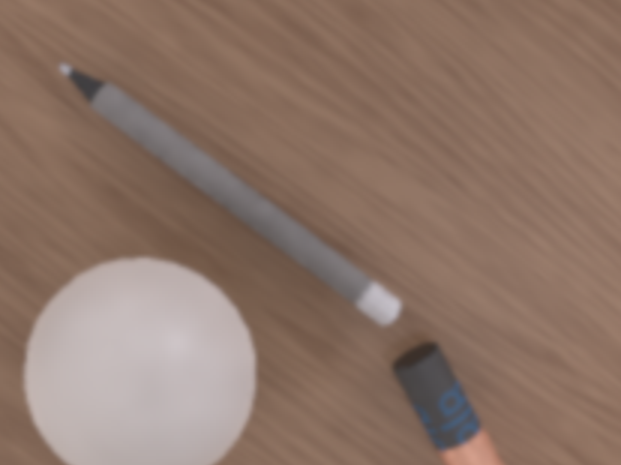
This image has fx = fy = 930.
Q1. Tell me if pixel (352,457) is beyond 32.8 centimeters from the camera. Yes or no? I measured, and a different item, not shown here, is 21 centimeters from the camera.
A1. No.

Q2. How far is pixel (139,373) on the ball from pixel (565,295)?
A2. 12.2 centimeters.

